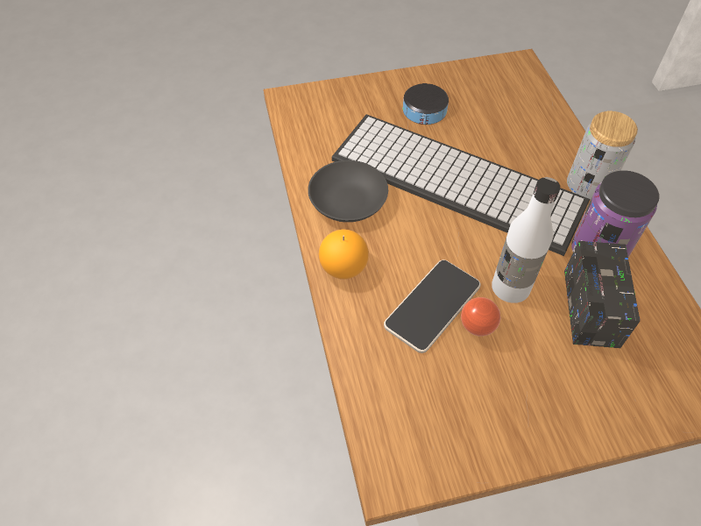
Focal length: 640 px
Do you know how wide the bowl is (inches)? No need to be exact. approximately 5 inches
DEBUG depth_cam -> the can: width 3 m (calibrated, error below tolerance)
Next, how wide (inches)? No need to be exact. Roughly 3 inches. The 3 m figure must have the wrong number or unit.
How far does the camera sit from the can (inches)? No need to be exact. approximately 47 inches
